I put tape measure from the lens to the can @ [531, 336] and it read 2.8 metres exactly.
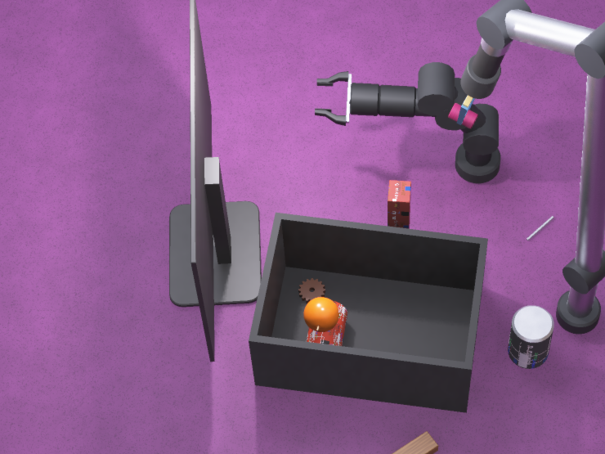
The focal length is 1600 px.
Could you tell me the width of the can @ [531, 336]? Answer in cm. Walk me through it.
Depth ≈ 280.0 cm (from the question)
Opposite edges: (510, 333), (550, 341)
Apparent span = √((550 - 510)² + (341 - 333)²) = 41 px
True span = depth · apparent span / focal length = 280.0 · 41 / 1600 = 7.2 cm
